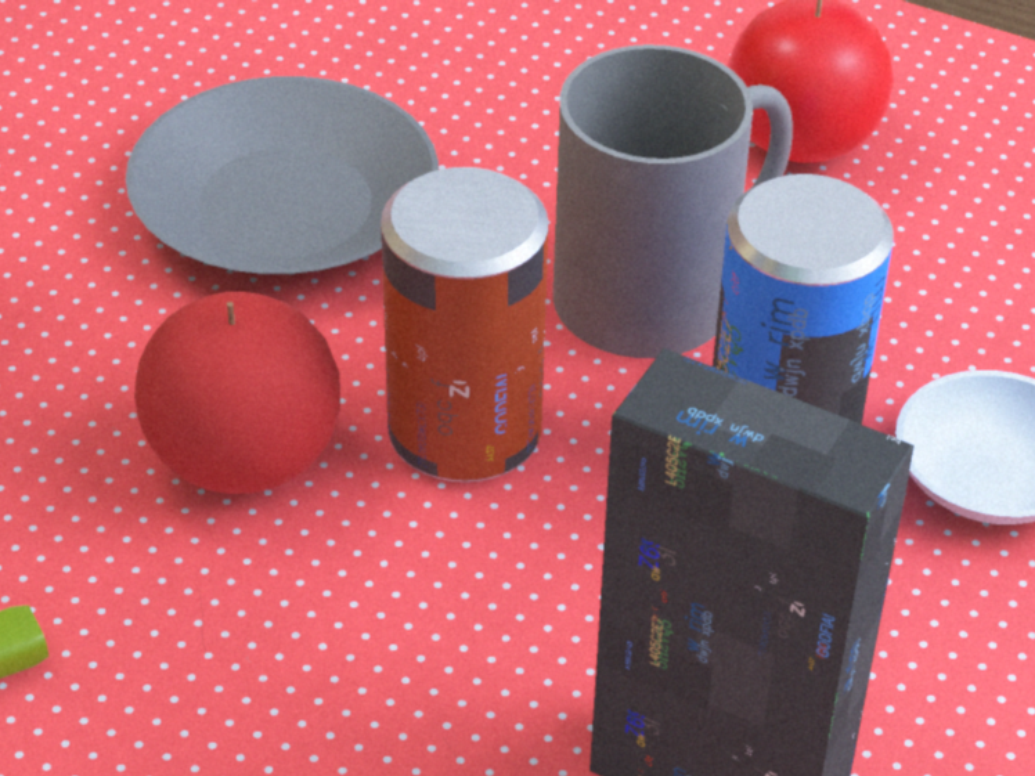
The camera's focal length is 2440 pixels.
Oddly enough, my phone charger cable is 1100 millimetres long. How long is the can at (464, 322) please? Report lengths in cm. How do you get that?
Distance ≈ 99.6 cm
Endpoints: (464, 168), (464, 480)
Apparent span = 480 − 168 = 312 px
True span = distance × apparent span ÷ focal length = 99.6 × 312 ÷ 2440 = 12.7 cm
